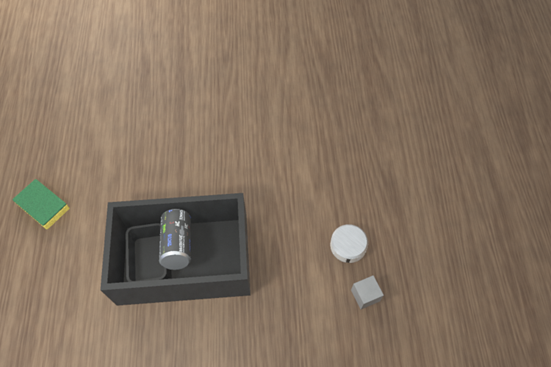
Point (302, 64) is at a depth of 1493 mm.
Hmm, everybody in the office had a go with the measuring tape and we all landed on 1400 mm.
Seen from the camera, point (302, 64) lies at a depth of 1400 mm.
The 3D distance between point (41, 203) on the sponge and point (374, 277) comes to 760 mm.
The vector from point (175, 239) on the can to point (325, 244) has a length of 333 mm.
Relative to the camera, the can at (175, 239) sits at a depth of 1037 mm.
